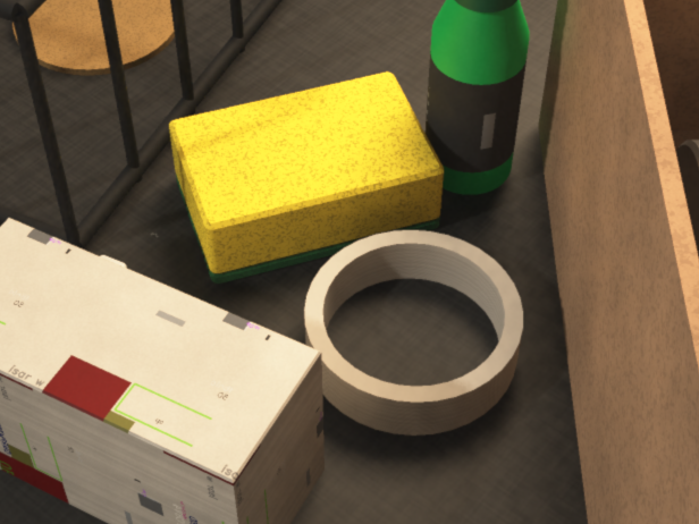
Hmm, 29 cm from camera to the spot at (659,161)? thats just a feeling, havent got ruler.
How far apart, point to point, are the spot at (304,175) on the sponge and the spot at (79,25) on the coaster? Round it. About 19 cm apart.
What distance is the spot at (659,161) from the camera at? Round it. Its depth is about 40 cm.
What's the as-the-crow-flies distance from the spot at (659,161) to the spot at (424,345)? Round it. Estimated: 19 cm.
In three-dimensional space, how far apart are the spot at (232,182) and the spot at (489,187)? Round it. Around 13 cm, point to point.
